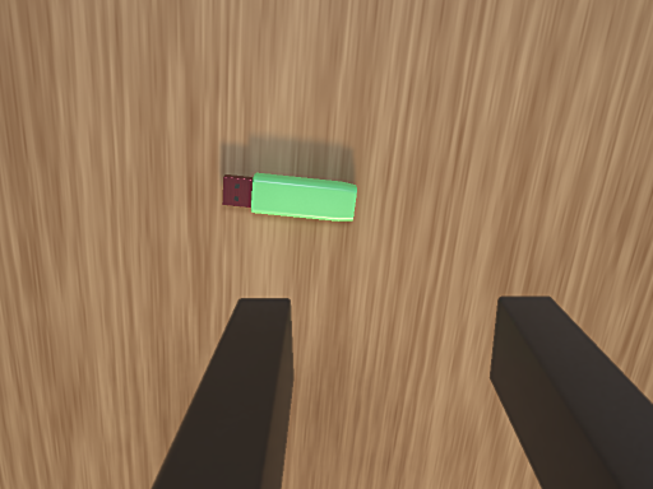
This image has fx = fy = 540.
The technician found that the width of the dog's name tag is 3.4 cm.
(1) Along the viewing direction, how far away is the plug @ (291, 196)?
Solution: 21.9 cm.
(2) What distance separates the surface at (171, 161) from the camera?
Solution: 22.2 cm.
